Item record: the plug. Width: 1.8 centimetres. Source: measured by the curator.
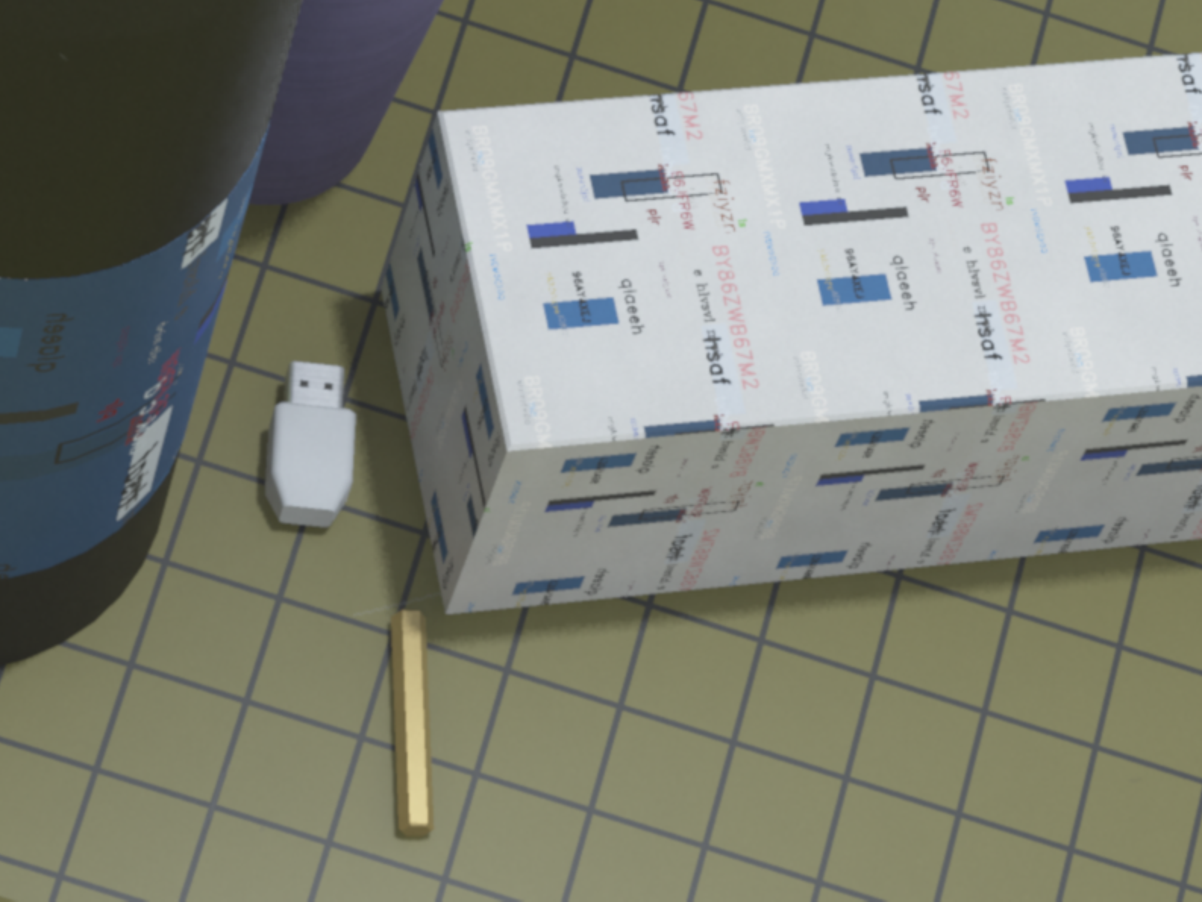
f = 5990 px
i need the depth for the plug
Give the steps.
Actual span ≈ 1.8 cm (given)
Opposite edges: (269, 441), (354, 446)
Apparent span = √((354 − 269)² + (446 − 441)²) = 85 px
Distance from the camera = focal length × actual span / apparent span = 5990 × 1.8 / 85 = 126.8 cm
